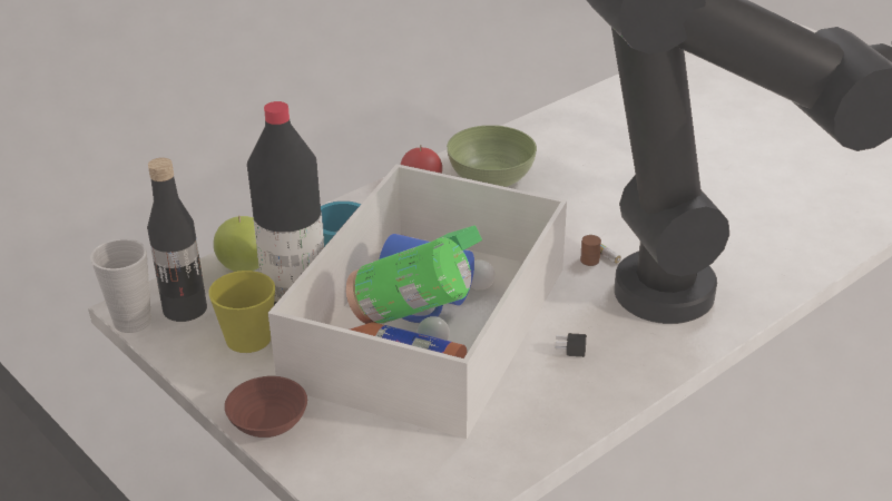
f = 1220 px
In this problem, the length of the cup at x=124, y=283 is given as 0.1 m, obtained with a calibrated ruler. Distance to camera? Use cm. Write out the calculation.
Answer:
Physical size = 10.0 cm, as given
Edge pixels: (113, 240), (143, 329)
Size in pixels = √((143 - 113)² + (329 - 240)²) = 94 px
Distance = focal length · physical size / size in pixels = 1220 · 10.0 / 94 = 129.8 cm
